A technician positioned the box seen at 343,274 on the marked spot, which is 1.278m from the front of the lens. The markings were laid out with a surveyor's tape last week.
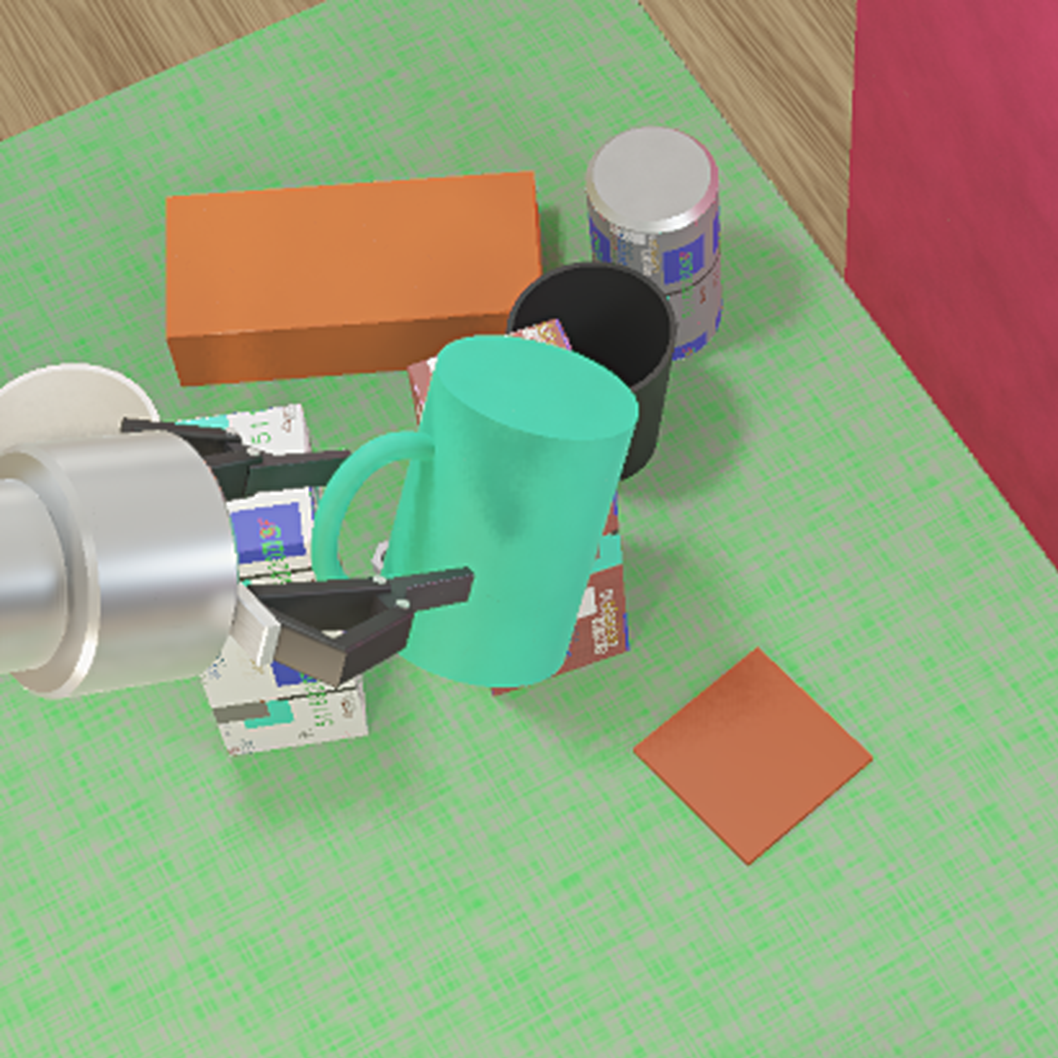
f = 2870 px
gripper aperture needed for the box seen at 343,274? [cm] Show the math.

Distance ~ 127.8 cm, as given
Edge pixels: (345, 184), (359, 371)
Apparent size = sqrt((359 - 345)**2 + (371 - 184)**2) = 188 px
Real size = distance * apparent size / focal length = 127.8 * 188 / 2870 = 8.4 cm
